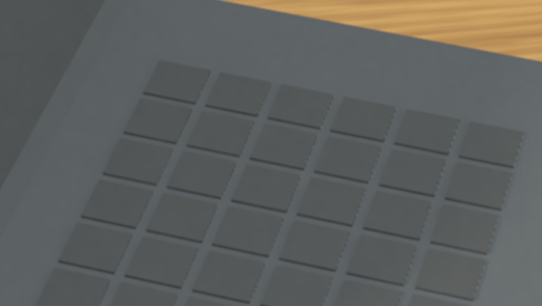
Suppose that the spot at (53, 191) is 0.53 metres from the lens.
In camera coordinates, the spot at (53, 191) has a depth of 0.53 metres.
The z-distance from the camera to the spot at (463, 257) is 0.517 metres.
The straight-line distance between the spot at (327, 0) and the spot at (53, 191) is 0.109 metres.
